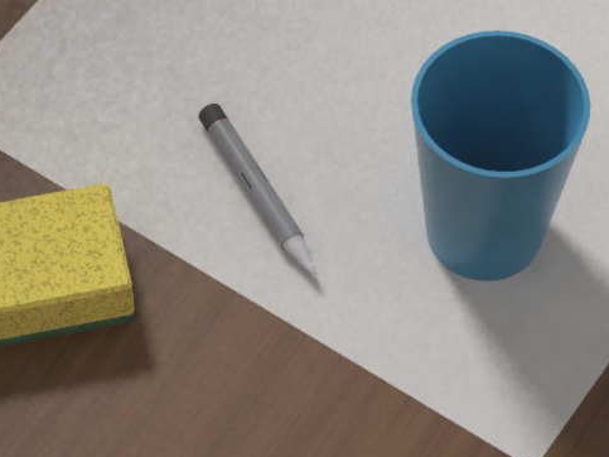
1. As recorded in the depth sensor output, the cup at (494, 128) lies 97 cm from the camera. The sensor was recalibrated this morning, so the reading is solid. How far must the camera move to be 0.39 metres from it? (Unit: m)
0.58 metres.
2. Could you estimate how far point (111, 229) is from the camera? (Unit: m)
0.96 metres.
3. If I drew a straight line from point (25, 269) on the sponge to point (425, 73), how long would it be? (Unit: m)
0.17 metres.
